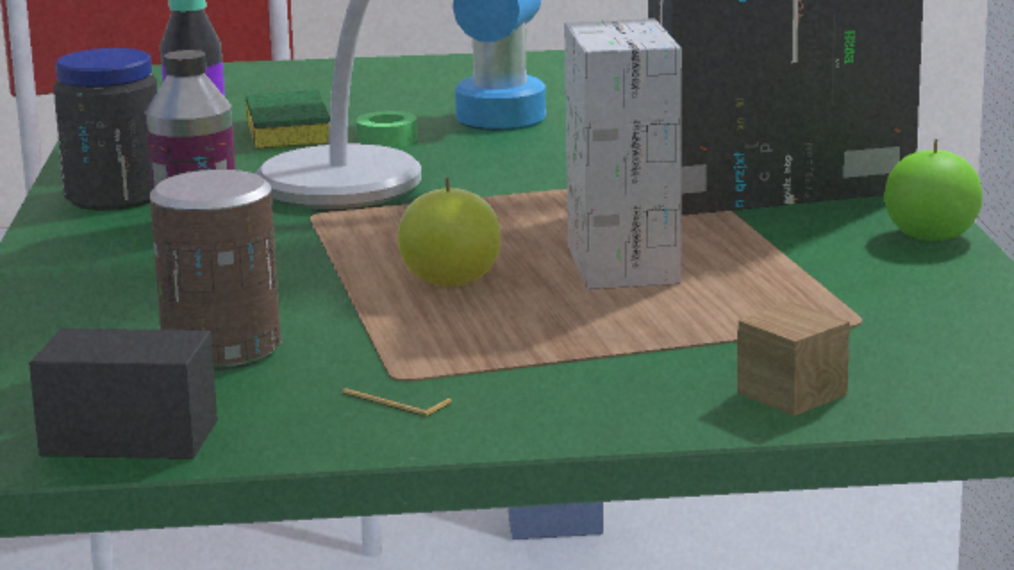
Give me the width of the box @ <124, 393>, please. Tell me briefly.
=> About 100 mm across.
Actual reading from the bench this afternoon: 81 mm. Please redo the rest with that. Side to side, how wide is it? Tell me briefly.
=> Using the given value, 81 mm.
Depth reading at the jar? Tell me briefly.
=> The camera is 1195 mm from the jar.
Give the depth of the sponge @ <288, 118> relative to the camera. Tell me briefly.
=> It's 1350 mm away.
